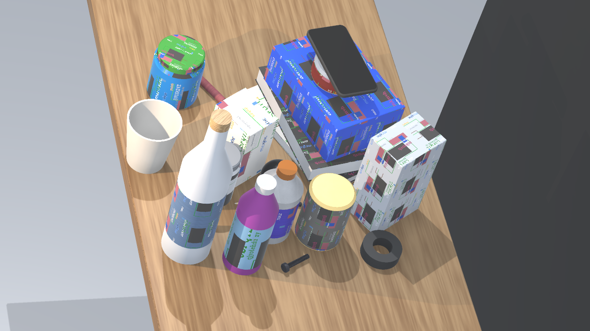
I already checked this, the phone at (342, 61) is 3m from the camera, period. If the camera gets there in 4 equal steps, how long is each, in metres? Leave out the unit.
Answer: 0.75
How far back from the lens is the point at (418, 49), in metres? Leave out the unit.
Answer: 4.47
